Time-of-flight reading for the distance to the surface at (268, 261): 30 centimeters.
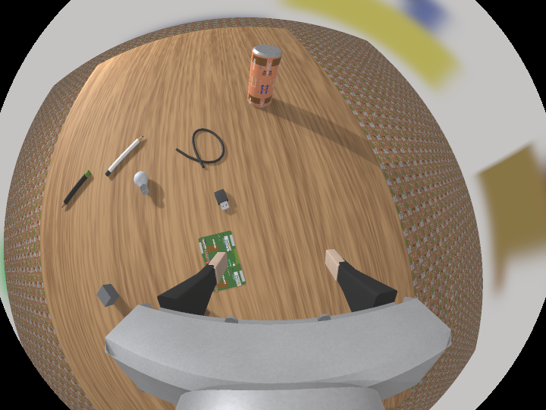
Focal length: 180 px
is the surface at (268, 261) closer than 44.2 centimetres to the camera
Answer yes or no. Yes
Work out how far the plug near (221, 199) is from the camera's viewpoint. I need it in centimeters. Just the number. 30.7
